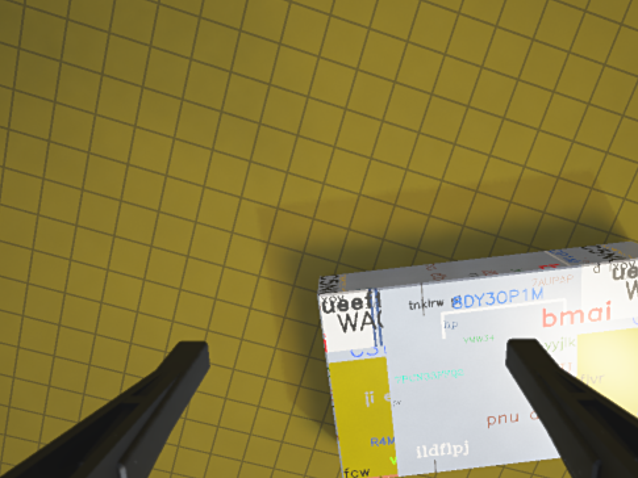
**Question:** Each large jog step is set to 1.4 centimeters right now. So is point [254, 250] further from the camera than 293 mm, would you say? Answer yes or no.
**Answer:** No.

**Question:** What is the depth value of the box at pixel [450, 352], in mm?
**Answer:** 183

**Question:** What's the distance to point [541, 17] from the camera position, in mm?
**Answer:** 174

